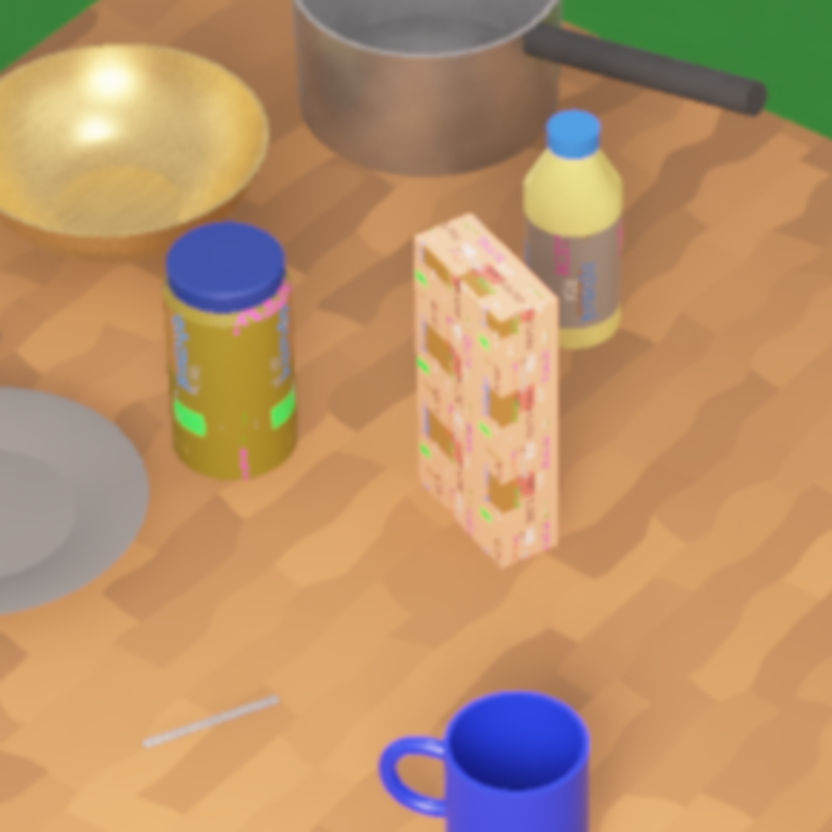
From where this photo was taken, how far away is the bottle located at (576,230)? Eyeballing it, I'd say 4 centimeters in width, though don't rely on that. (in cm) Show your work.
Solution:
Physical span ≈ 5.5 cm
Endpoints: (524, 230), (618, 230)
Span in pixels = 618 - 524 = 94 px
Focal length ≈ 4650 px
Depth = focal length × physical span / span in pixels = 4650 × 5.5 / 94 = 272.1 cm
